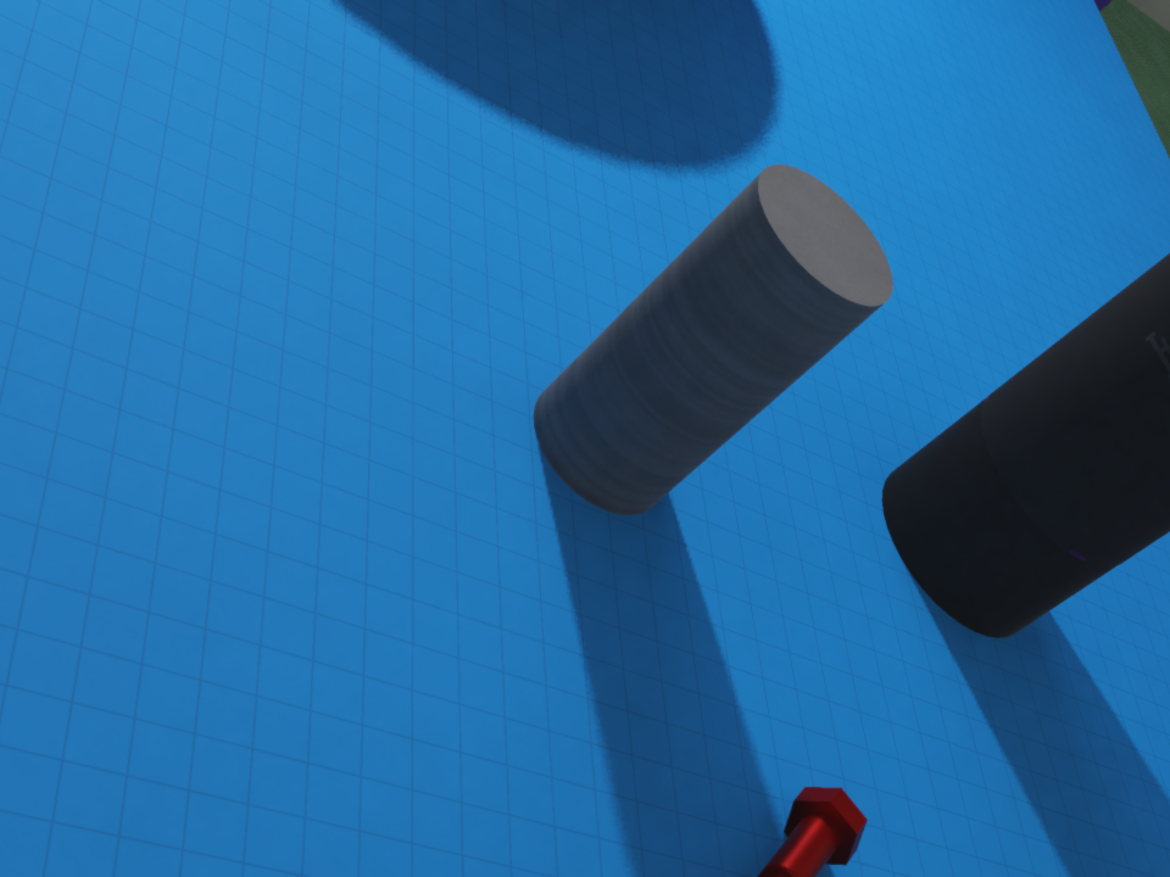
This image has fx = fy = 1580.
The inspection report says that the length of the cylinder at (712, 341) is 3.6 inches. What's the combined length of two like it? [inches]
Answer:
7.2
